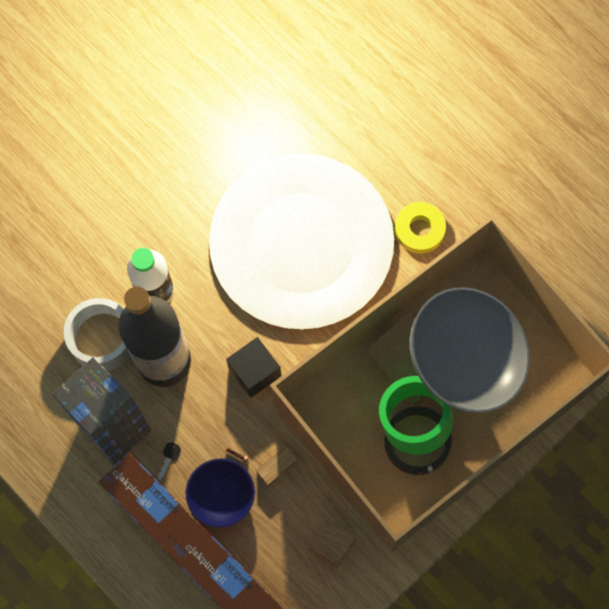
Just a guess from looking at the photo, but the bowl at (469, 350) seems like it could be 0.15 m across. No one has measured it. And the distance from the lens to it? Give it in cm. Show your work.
Physical size ≈ 16.1 cm
Opposite edges: (410, 349), (528, 349)
Apparent size = 528 - 410 = 118 px
Focal length ≈ 1450 px
Depth = focal length * physical size / apparent size = 1450 * 16.1 / 118 = 197.8 cm
